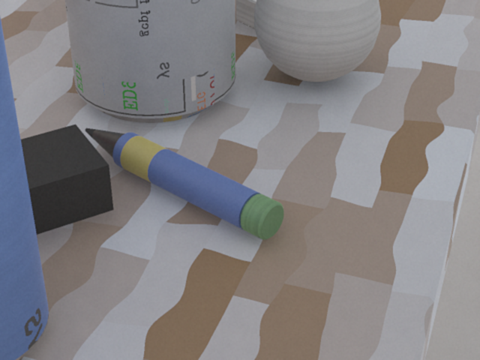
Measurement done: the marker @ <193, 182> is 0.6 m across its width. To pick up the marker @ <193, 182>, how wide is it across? That 0.6 m doesn't fit this picture. I'd estimate 0.6 inches.
